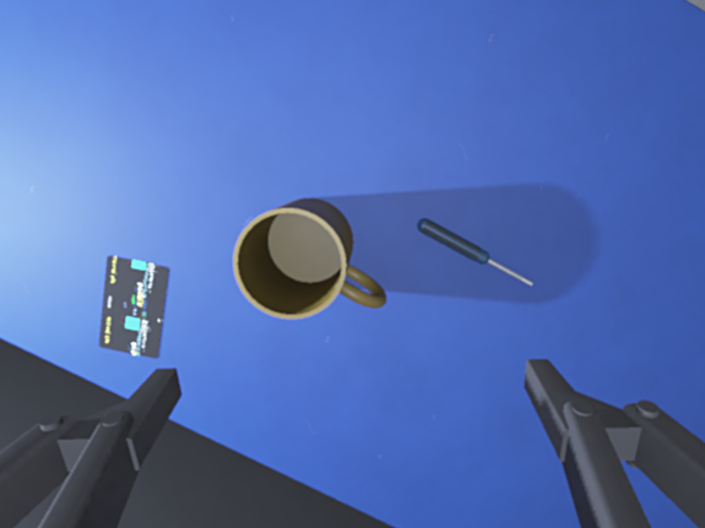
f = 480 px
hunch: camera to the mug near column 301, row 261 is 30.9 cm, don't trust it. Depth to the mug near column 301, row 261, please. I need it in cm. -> 40.3 cm
